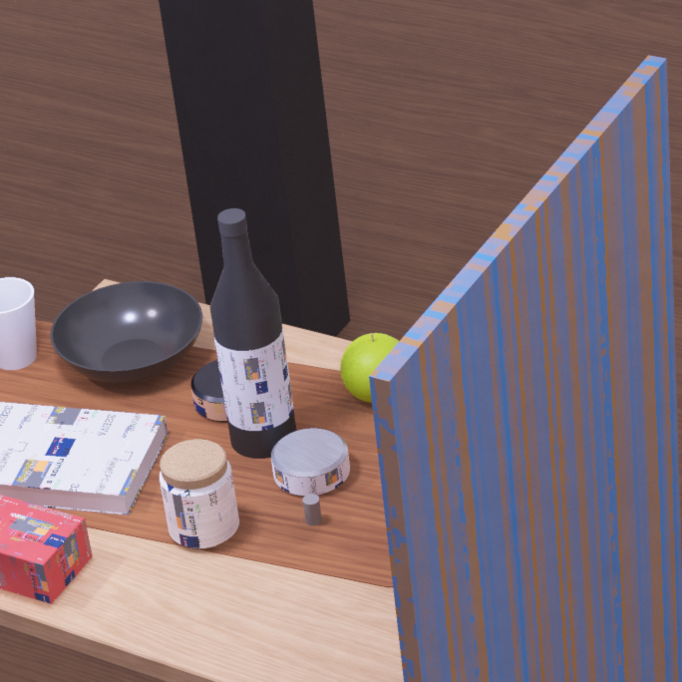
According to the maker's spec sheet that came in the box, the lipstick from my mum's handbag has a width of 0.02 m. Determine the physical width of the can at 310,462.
Around 0.08 m, I'd say.
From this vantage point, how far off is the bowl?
It's about 3.12 m away.
